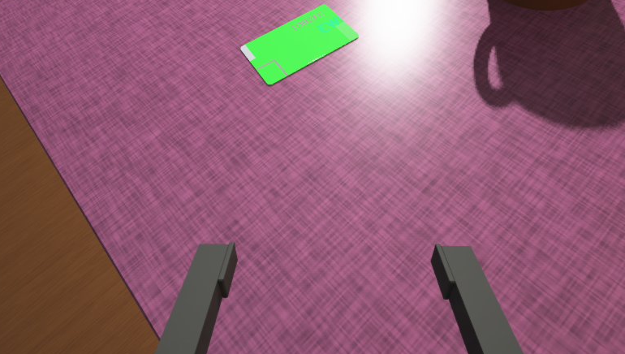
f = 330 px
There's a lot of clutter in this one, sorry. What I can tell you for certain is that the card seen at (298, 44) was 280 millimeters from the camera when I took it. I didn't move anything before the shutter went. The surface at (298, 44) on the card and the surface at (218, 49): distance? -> ~70 millimeters
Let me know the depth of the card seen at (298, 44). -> 280 millimeters
